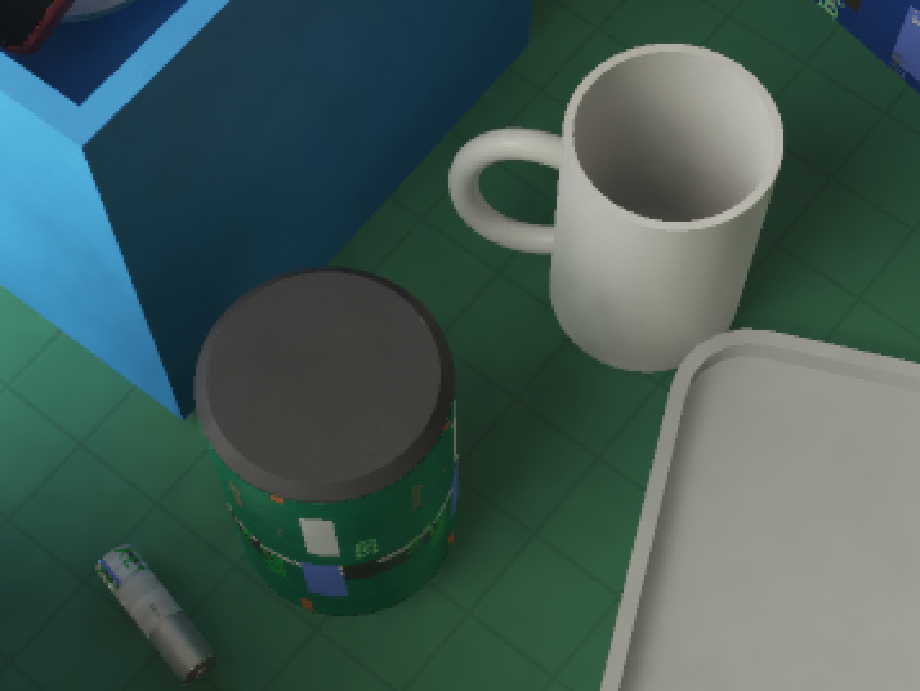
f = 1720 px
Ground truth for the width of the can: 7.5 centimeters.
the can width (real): 7.5 centimeters.
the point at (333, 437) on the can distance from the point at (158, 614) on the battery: 12.5 centimeters.
